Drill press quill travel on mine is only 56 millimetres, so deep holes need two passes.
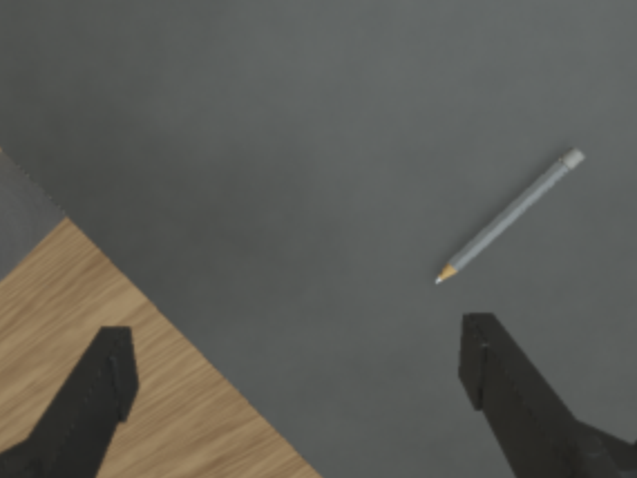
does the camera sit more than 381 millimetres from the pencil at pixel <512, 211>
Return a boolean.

false

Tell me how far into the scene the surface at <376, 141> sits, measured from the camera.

302 millimetres

